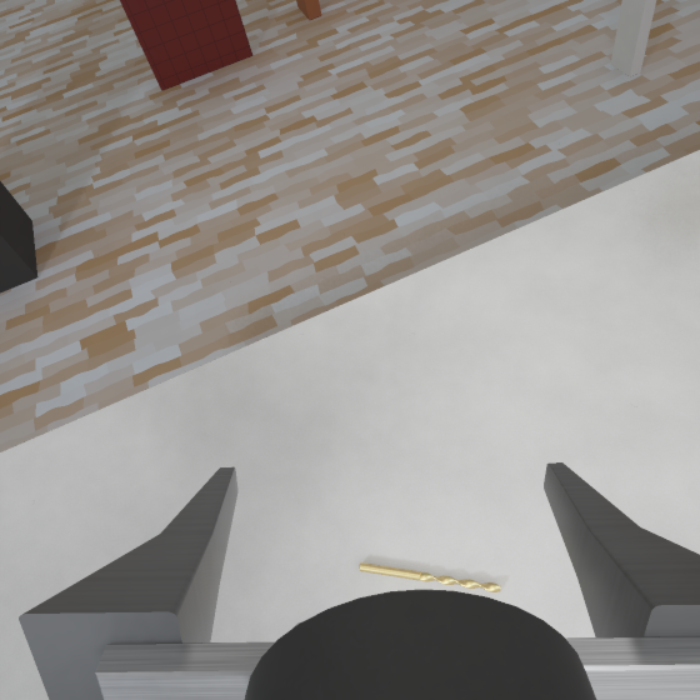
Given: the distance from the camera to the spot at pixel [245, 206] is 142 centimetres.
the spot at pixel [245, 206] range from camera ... 142 centimetres.
